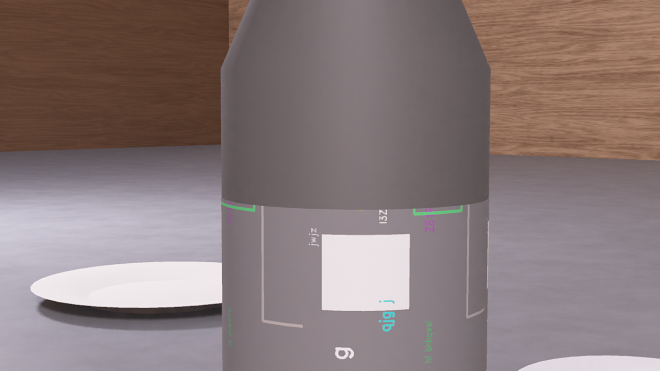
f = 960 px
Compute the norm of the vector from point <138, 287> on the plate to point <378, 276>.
~28.2 inches
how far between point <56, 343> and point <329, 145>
~21.2 inches
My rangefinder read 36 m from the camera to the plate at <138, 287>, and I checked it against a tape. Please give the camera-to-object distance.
That 36 m doesn't fit this picture. I'd estimate 36.3 inches.
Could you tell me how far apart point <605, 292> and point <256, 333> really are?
~28.9 inches
